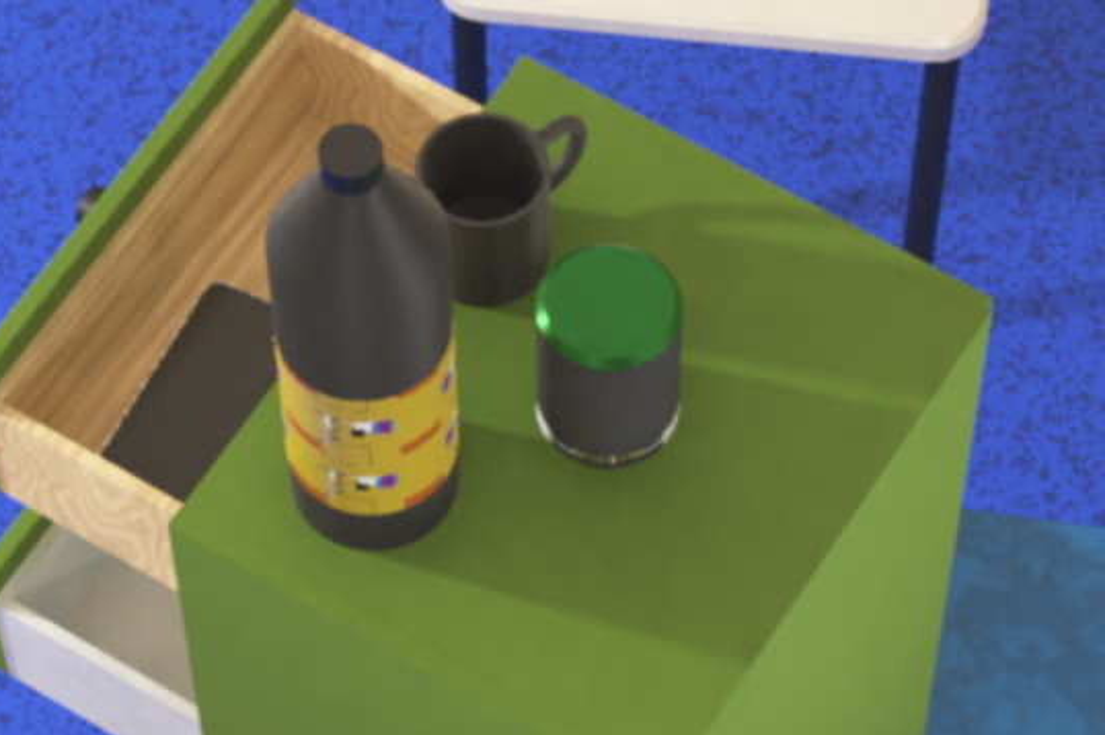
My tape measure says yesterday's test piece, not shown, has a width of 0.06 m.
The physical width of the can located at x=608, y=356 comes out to 0.07 m.
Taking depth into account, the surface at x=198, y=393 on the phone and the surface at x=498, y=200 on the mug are 0.21 m apart.
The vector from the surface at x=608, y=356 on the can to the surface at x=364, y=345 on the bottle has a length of 0.16 m.
